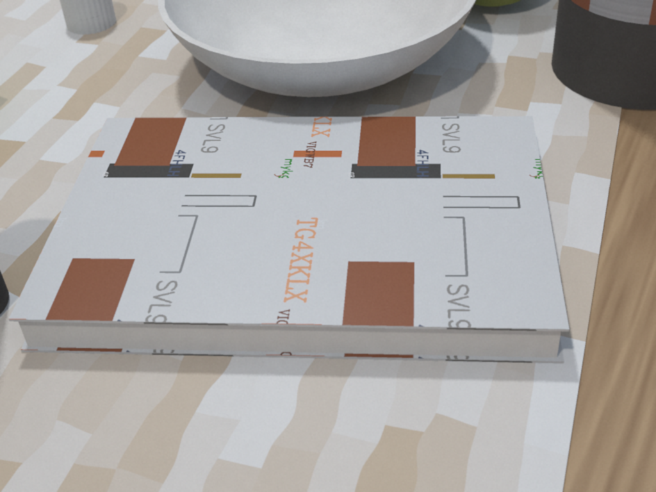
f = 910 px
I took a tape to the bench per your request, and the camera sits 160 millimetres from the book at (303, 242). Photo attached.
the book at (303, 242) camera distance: 160 millimetres.
